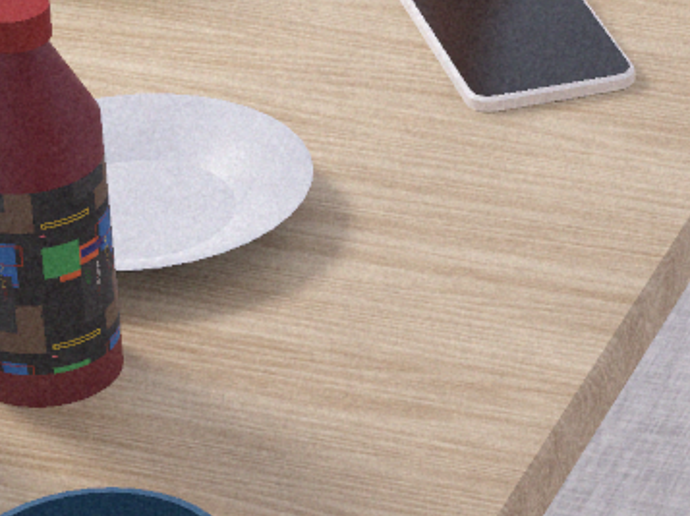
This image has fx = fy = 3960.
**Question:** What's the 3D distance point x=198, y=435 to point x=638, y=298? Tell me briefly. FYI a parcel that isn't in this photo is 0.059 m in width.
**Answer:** The straight-line distance between point x=198, y=435 and point x=638, y=298 is 0.2 m.

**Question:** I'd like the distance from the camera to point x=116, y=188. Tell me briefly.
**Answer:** Point x=116, y=188 sits 1.69 m from the camera.

